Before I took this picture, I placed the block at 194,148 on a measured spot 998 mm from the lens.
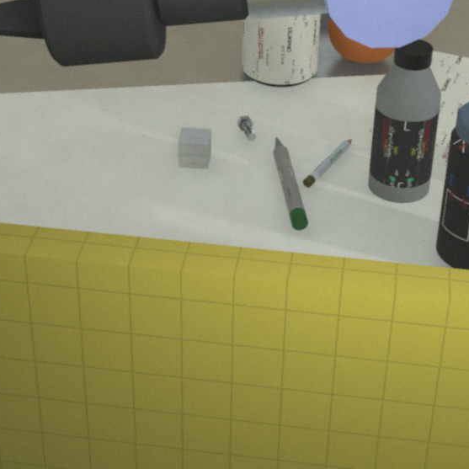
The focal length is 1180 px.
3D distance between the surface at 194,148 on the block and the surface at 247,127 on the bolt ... 71 mm.
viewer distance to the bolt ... 1051 mm.
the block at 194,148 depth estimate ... 998 mm.
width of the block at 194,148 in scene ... 28 mm.
